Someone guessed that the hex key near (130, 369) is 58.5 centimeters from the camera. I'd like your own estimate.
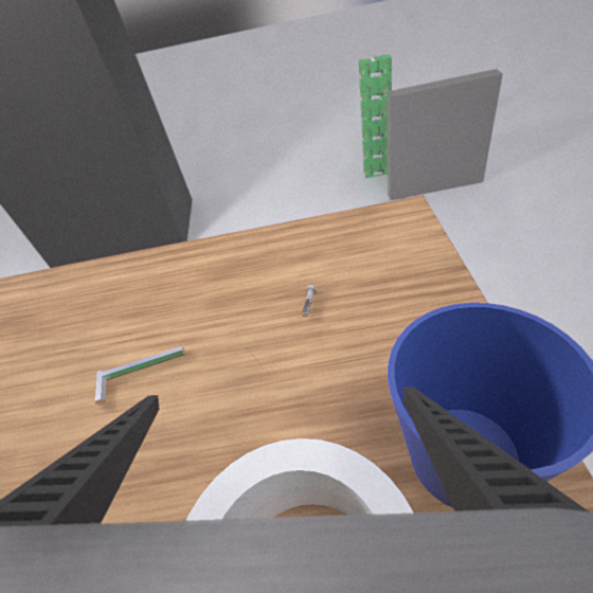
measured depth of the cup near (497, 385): 22.7 centimeters
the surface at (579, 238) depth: 138 centimeters
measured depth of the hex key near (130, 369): 31.1 centimeters
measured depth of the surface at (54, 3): 109.1 centimeters
